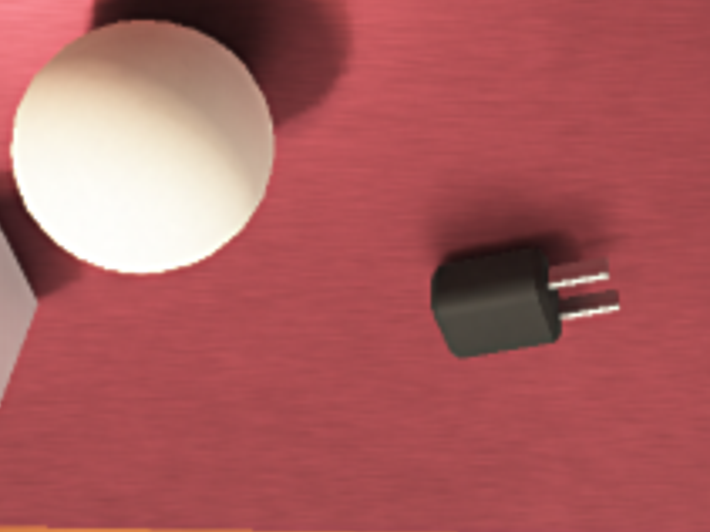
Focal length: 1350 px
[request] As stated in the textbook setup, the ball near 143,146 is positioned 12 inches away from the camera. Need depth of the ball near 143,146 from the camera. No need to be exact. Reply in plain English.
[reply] The camera is 12 inches from the ball near 143,146.
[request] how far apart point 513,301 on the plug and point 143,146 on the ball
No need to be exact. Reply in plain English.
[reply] 5 inches
